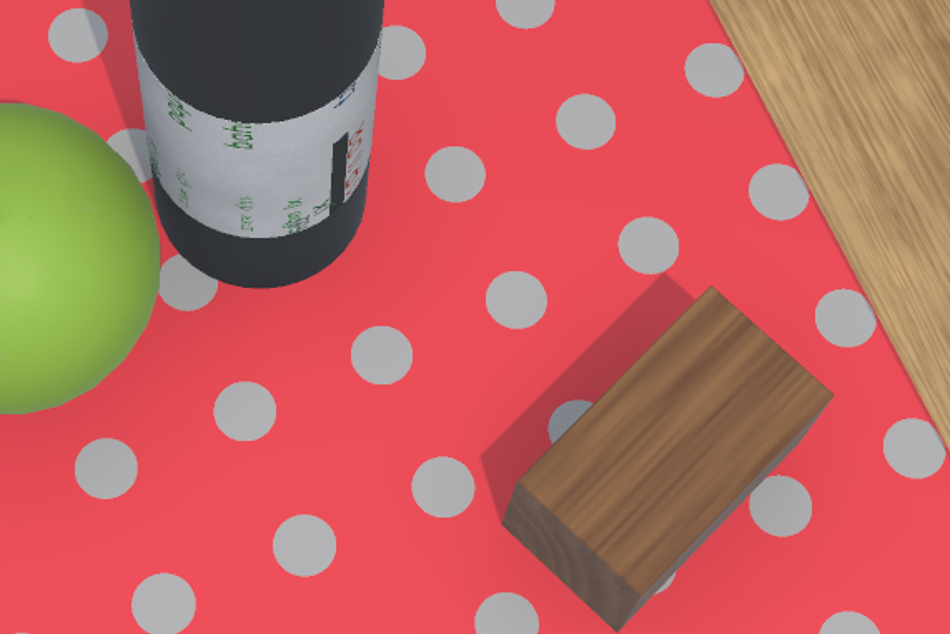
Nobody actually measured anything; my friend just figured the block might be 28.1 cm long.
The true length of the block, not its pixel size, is 8.3 cm.
